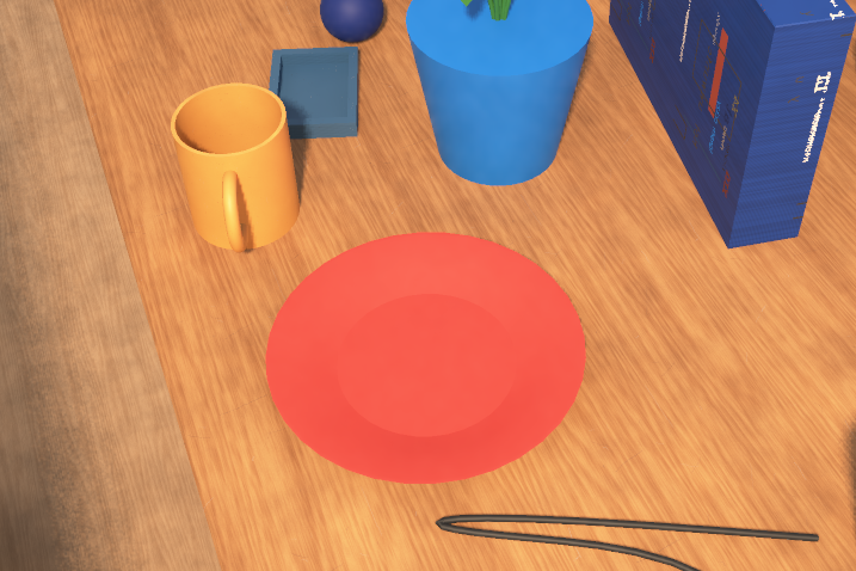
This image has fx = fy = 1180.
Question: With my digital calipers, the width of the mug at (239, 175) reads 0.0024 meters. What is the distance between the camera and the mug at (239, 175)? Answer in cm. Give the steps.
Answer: 0.0024 meters can't be right, so I'll go by the picture.
Physical size ≈ 8.0 cm
Opposite edges: (182, 179), (292, 154)
Apparent size = √((292 - 182)² + (179 - 154)²) = 113 px
Distance from the camera = focal length × physical size / apparent size = 1180 × 8.0 / 113 = 83.5 cm
